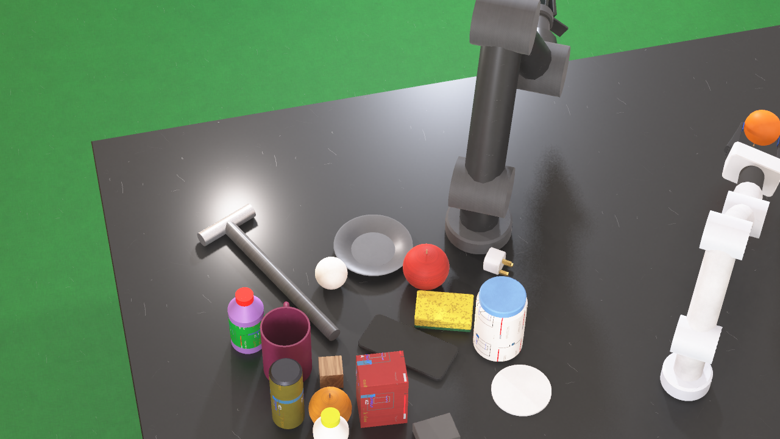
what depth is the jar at Approx. 2.62 m
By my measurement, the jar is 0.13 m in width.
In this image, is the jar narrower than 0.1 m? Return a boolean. False
